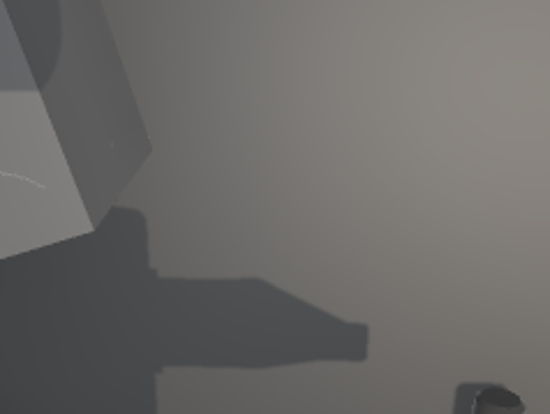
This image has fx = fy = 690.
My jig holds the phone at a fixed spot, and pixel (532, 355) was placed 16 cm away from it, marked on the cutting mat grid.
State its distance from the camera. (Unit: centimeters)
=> 16 cm
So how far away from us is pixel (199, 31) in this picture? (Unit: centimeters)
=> Approximately 13.9 cm
